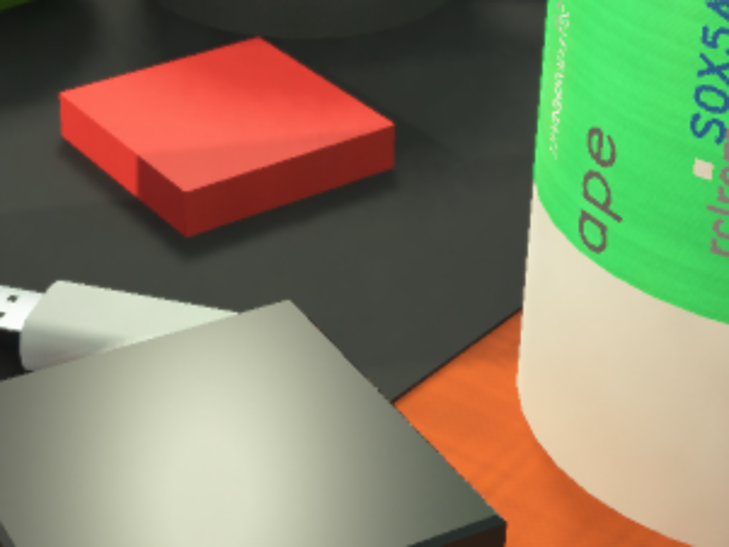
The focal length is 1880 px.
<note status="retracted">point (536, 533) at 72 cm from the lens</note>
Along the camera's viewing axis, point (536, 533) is 28.6 cm out.
